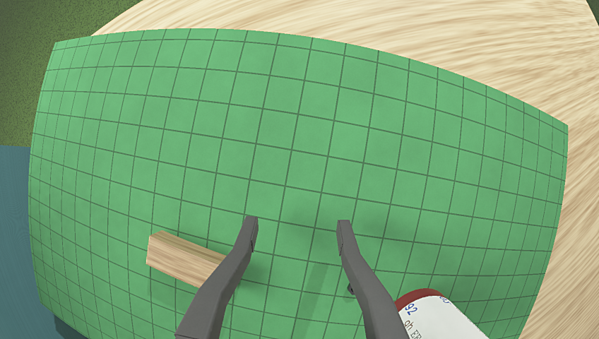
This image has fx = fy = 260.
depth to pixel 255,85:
17.9 centimetres.
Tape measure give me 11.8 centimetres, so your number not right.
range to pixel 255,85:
11.8 centimetres.
